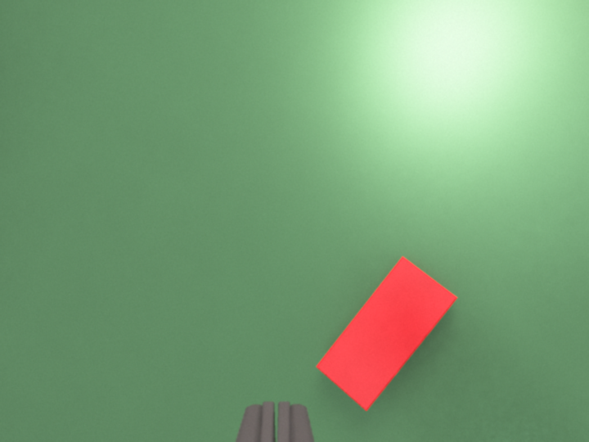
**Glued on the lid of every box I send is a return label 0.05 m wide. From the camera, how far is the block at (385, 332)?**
0.335 m

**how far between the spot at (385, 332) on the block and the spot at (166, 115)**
0.289 m

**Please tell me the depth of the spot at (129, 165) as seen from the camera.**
0.449 m

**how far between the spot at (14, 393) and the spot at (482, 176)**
0.491 m

